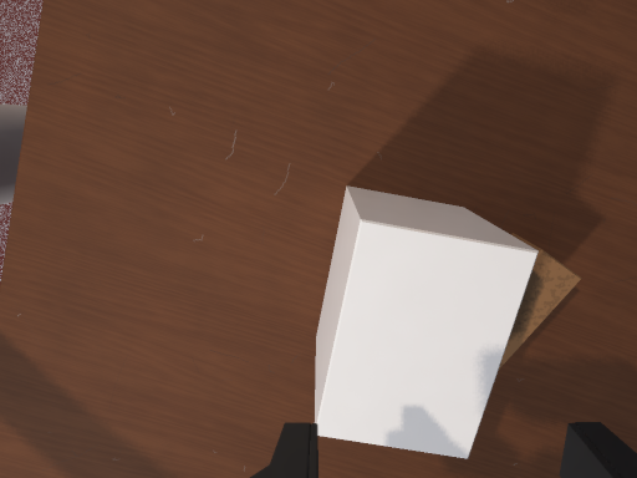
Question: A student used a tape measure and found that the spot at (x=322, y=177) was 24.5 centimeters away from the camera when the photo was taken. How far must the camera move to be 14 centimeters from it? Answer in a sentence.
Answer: It works out to 10.5 centimeters.

